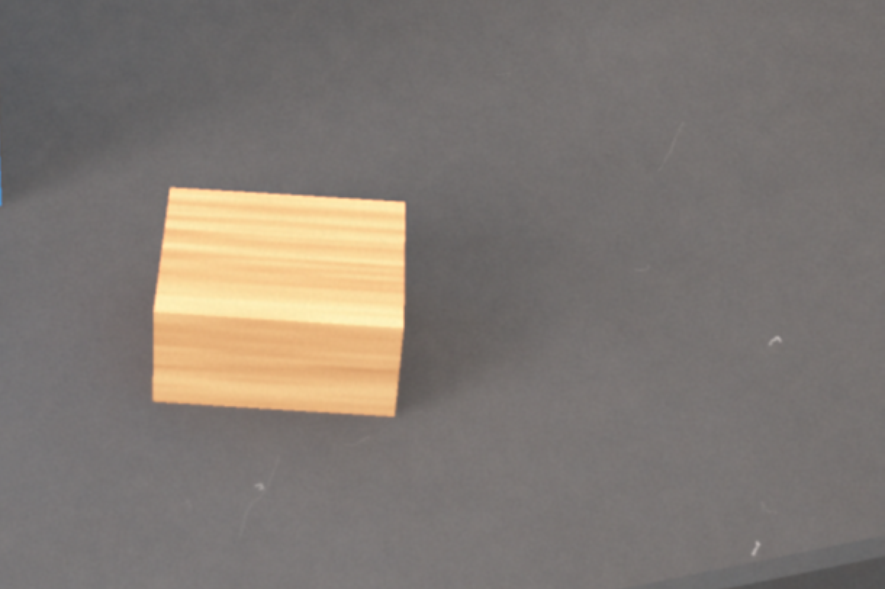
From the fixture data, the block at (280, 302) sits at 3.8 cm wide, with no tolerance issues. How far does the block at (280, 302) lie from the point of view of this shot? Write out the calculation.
Real span = 3.8 cm (from the question)
Endpoints: (156, 294), (402, 309)
Apparent span = √((402 - 156)² + (309 - 294)²) = 246 px
Focal length ≈ 2350 px
Depth = focal length · real span / apparent span = 2350 · 3.8 / 246 = 36.3 cm
